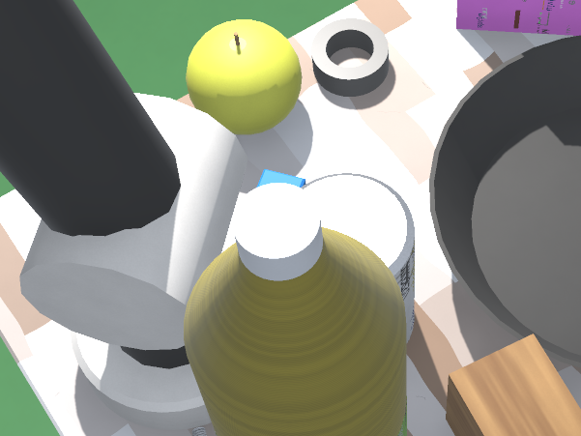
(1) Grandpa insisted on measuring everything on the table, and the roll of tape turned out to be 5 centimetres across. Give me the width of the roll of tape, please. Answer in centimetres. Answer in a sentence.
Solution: The stated value is 5 centimetres.
